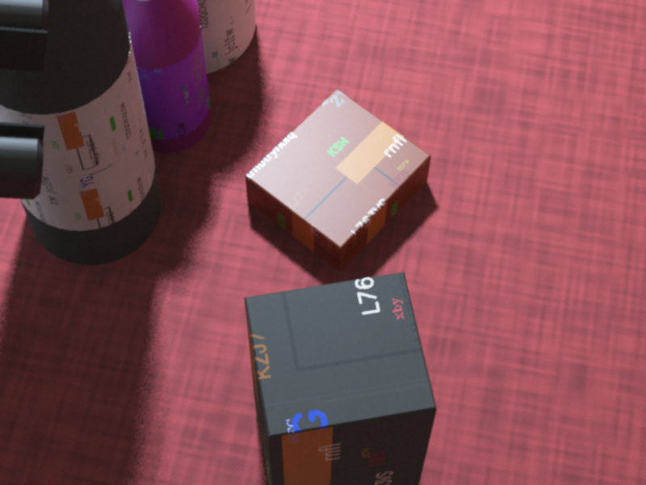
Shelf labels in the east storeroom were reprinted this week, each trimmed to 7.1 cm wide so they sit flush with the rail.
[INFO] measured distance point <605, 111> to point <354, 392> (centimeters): 30.8
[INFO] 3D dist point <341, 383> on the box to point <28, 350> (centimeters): 22.1
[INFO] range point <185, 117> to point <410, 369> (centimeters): 24.5
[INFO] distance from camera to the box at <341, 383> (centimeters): 56.2
